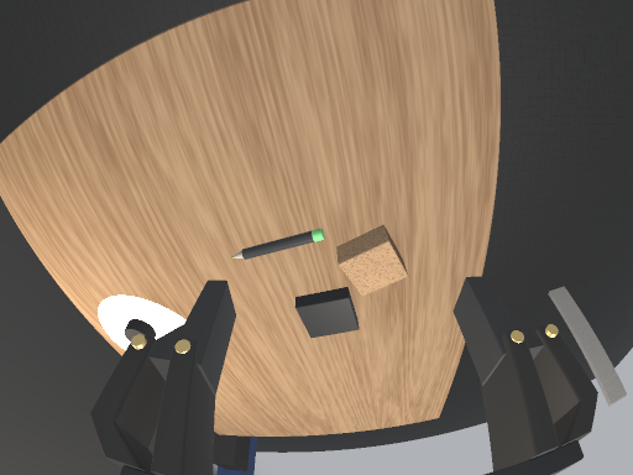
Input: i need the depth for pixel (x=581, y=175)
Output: 118 cm or so.
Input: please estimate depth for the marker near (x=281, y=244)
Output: Close to 36 cm.
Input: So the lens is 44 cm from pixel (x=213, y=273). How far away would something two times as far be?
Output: That comes to 88 cm.
